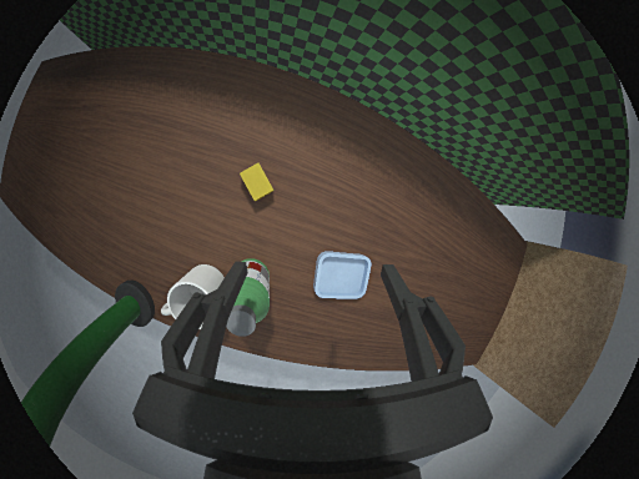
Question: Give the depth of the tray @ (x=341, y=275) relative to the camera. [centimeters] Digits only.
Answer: 35.8

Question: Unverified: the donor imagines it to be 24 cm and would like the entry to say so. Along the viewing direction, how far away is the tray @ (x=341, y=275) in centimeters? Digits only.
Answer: 35.8

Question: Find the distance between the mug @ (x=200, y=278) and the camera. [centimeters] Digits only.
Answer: 24.9

